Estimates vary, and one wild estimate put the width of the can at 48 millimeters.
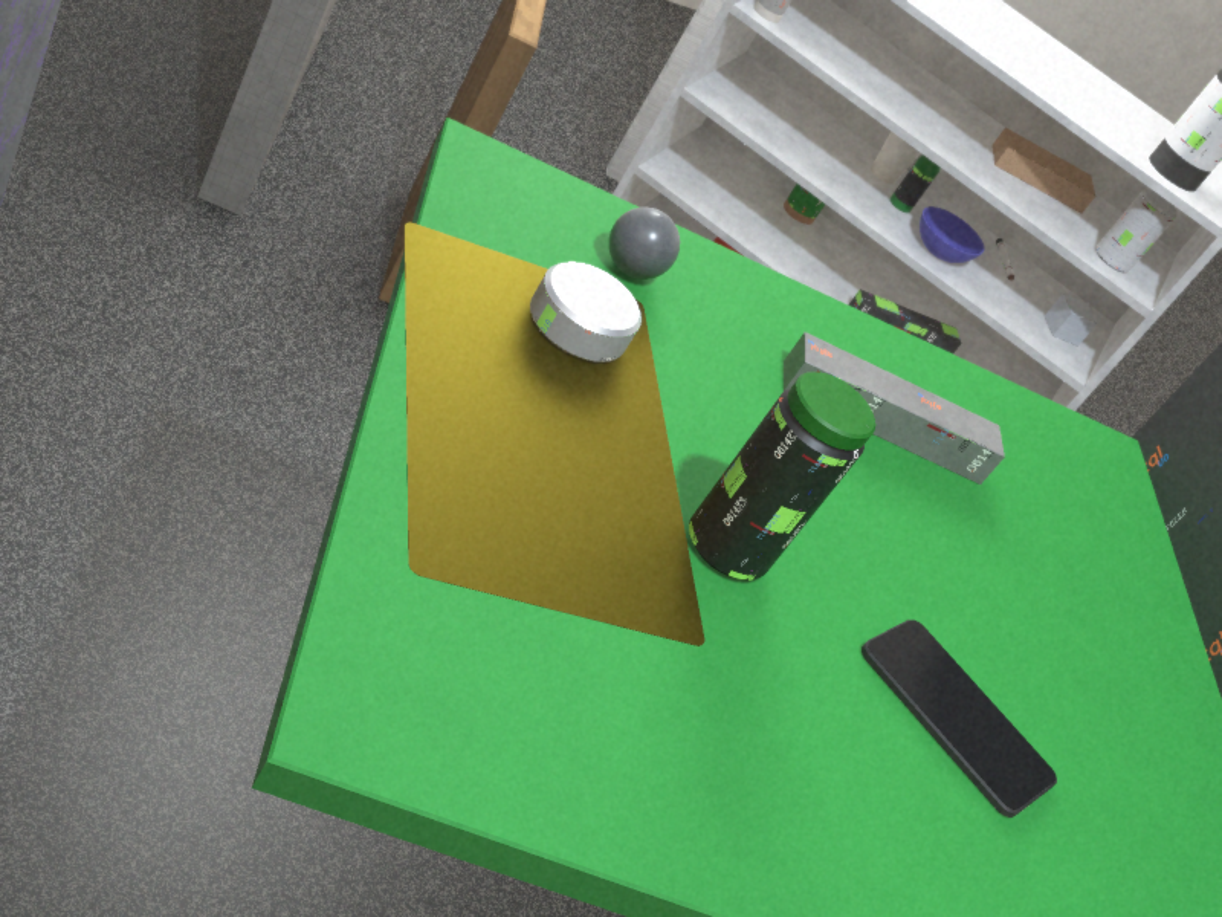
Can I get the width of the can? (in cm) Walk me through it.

Depth: about 123.1 cm
Endpoints: (540, 286), (631, 338)
Span in pixels = sqrt((631 - 540)^2 + (338 - 286)^2) = 105 px
Focal length: about 1590 px
Actual span = depth * span in pixels / focal length = 123.1 * 105 / 1590 = 8.1 cm
